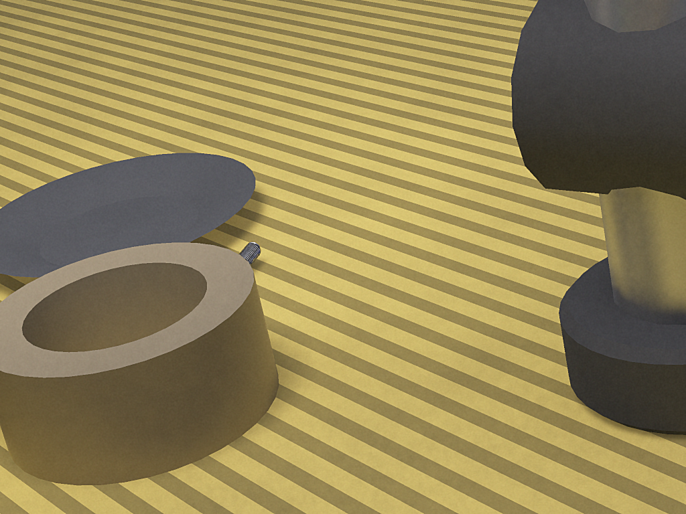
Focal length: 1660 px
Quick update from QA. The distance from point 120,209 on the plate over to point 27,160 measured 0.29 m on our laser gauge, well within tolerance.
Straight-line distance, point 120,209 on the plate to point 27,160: 0.29 m.
